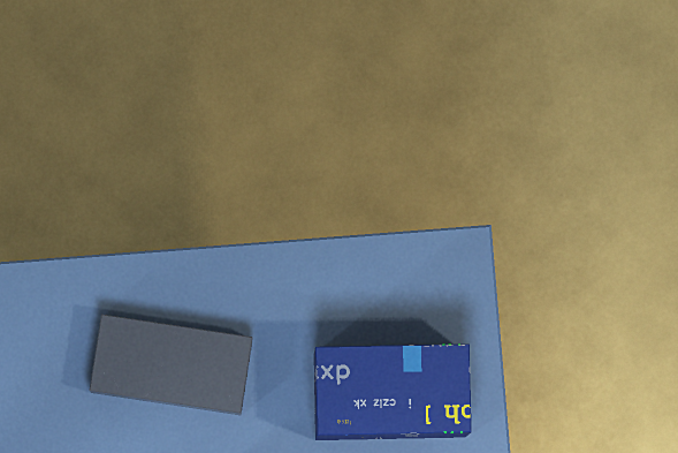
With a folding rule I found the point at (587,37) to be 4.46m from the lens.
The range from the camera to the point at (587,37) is 4.46m.
